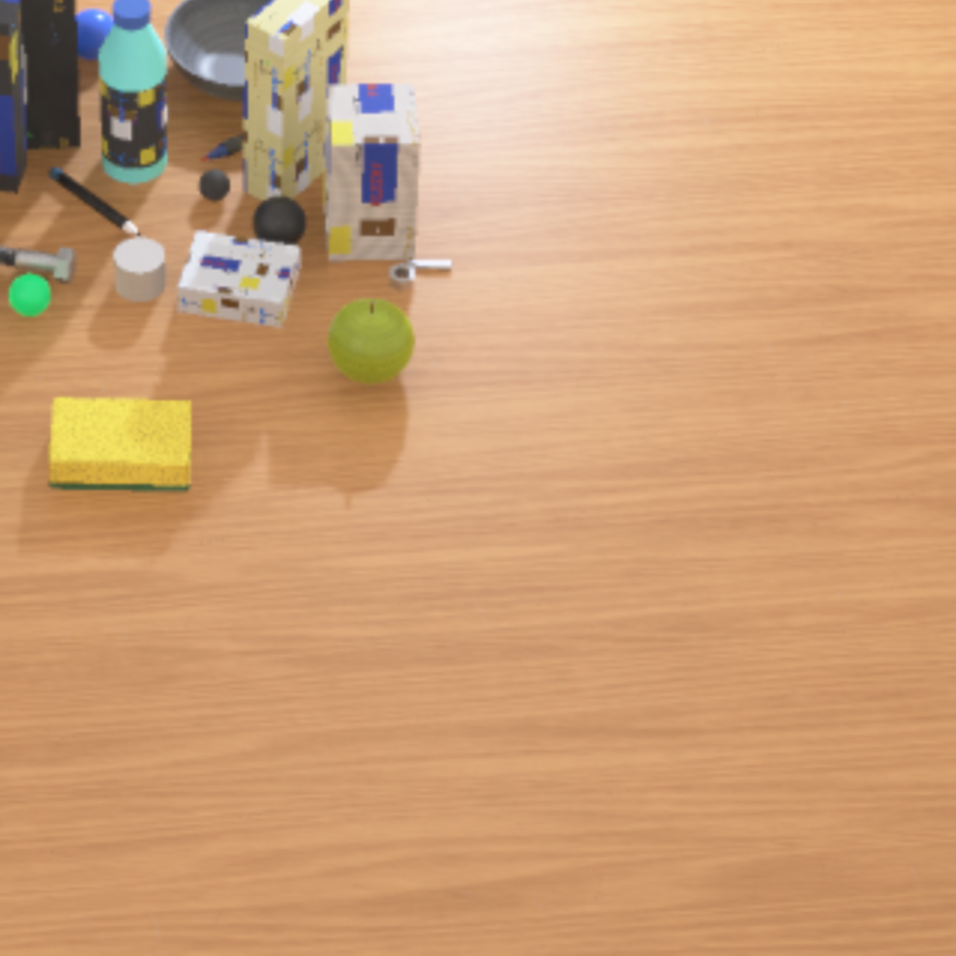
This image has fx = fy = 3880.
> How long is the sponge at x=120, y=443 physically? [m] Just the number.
0.1
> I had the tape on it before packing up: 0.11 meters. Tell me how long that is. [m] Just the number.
0.11
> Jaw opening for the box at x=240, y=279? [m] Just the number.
0.09
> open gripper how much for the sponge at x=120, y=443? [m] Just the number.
0.07
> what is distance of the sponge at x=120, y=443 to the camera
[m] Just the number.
3.1
